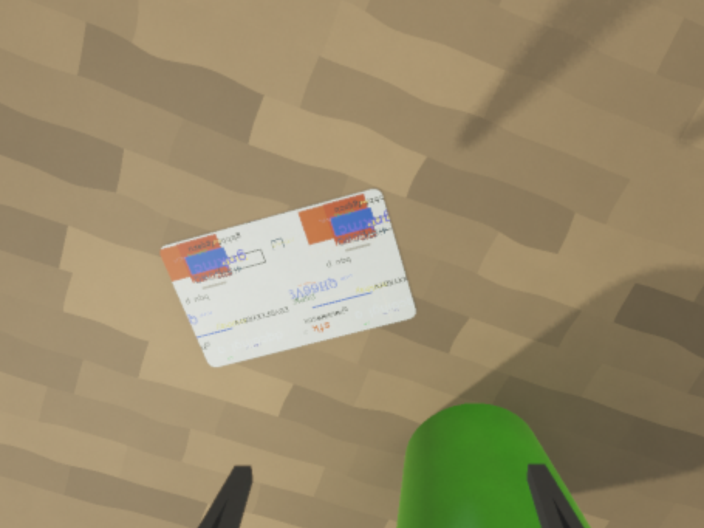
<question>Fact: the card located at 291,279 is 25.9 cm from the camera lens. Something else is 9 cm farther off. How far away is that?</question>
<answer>34.9 cm.</answer>
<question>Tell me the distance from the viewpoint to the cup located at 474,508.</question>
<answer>About 21.2 cm.</answer>
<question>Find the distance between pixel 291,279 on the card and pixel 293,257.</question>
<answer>About 1.1 cm.</answer>
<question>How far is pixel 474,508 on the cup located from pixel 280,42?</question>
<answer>About 20.3 cm.</answer>
